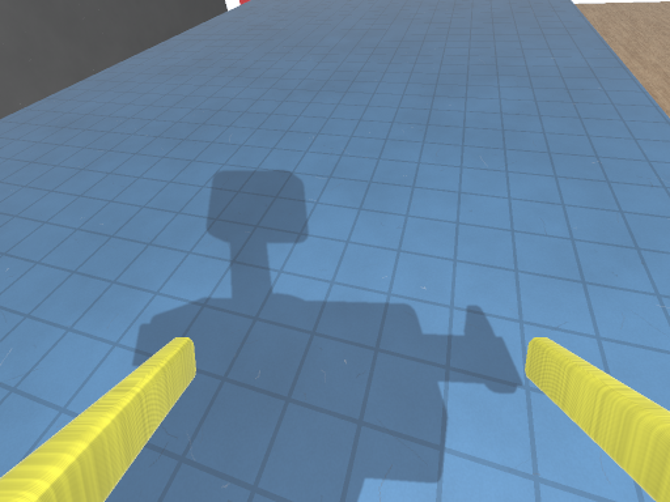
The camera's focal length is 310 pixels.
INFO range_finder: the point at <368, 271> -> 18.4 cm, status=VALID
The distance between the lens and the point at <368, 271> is 18.4 cm.
